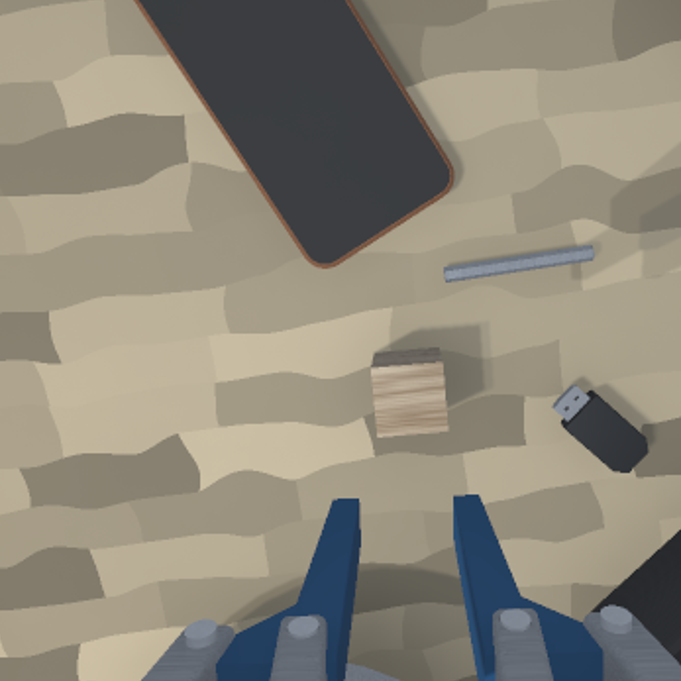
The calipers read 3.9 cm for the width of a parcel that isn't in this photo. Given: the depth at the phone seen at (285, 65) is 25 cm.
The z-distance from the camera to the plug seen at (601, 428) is 26.3 cm.
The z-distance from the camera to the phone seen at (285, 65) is 25 cm.
